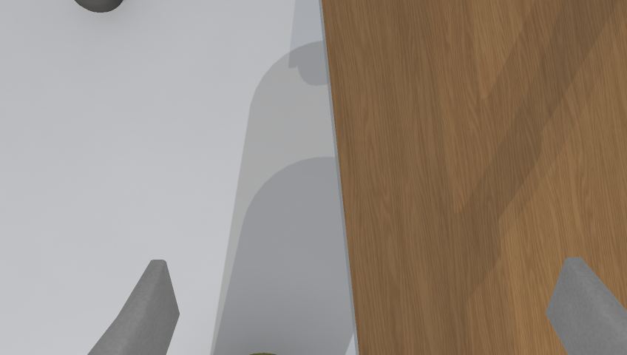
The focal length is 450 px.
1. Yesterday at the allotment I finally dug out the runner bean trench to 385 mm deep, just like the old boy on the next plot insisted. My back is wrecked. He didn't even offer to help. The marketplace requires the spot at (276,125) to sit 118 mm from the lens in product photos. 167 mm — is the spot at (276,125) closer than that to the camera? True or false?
False
